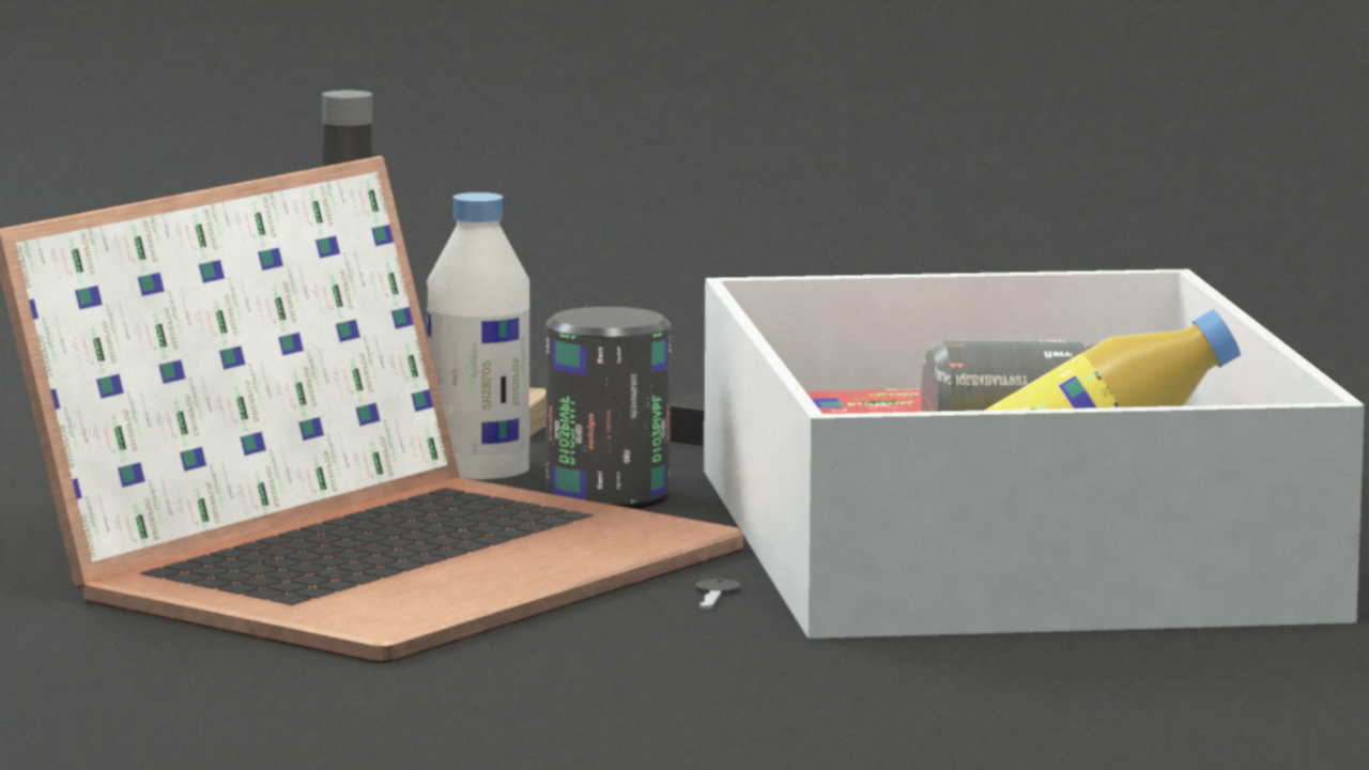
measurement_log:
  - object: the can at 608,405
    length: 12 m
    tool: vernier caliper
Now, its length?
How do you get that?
12 m can't be right, so I'll go by the picture.
Distance from the camera ≈ 286.8 cm
Endpoints: (608, 307), (608, 504)
Span in the image = 504 - 307 = 197 px
Focal length ≈ 4850 px
Real span = distance from the camera × span in the image / focal length = 286.8 × 197 / 4850 = 11.6 cm
